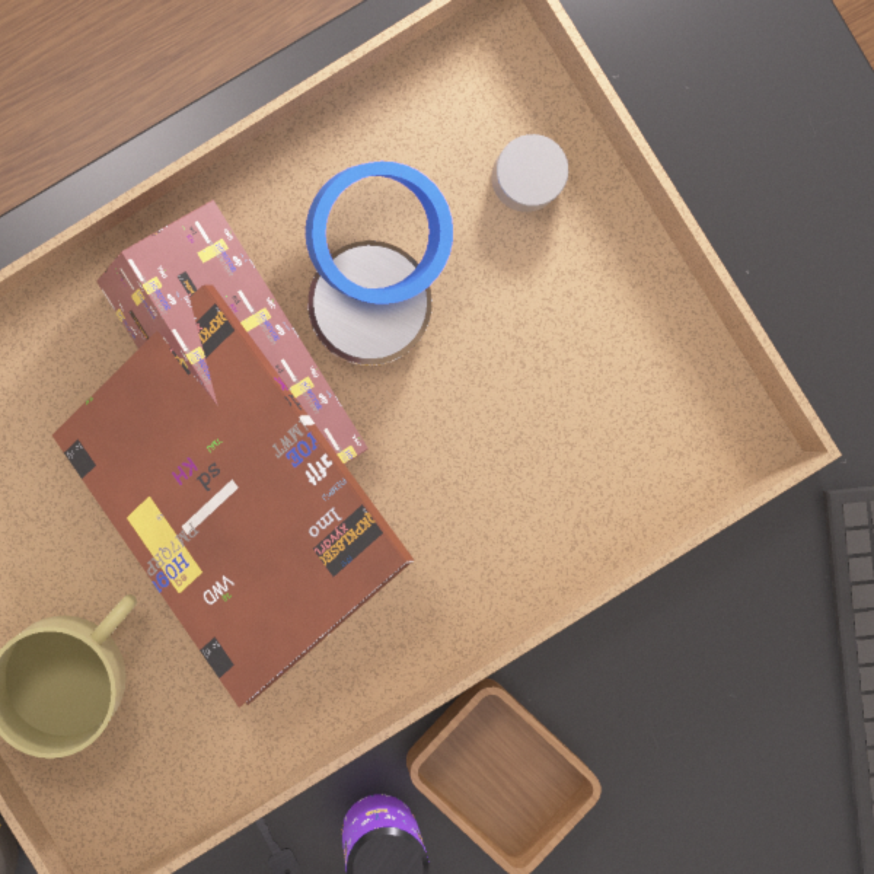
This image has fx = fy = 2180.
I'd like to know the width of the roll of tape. 0.1 m
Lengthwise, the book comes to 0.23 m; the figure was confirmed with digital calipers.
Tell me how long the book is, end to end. 0.23 m
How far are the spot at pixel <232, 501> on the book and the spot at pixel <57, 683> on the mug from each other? 0.2 m
